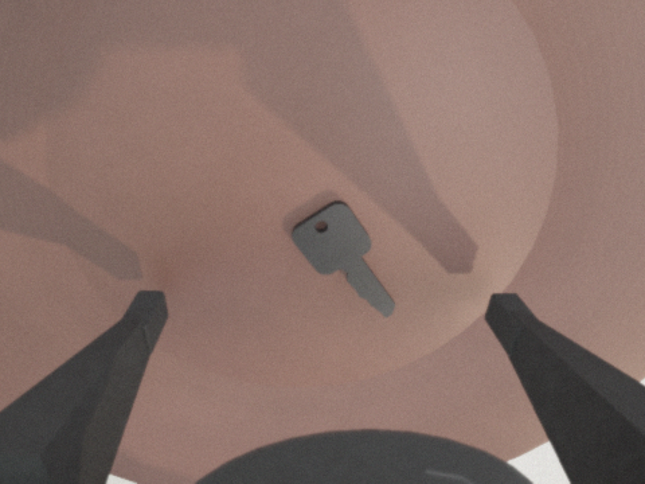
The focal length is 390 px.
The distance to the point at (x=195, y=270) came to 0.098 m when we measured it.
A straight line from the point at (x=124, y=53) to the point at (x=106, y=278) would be 0.055 m long.
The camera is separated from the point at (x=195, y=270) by 0.098 m.
